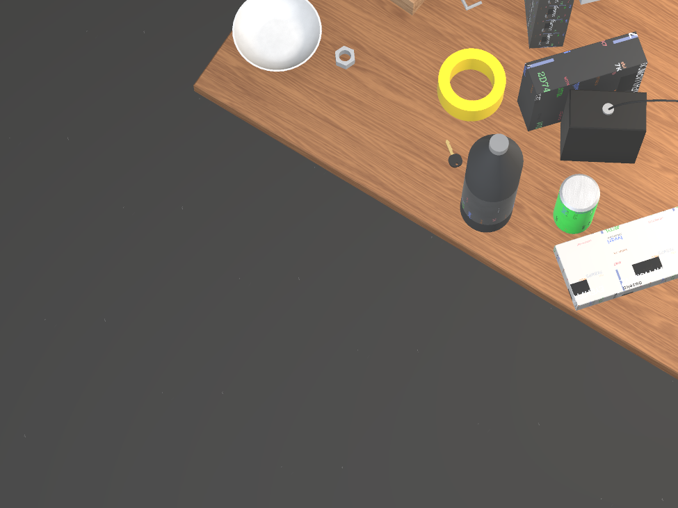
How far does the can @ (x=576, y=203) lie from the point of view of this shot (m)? approx. 3.83m
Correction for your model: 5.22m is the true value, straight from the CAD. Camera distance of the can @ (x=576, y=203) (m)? 5.22m
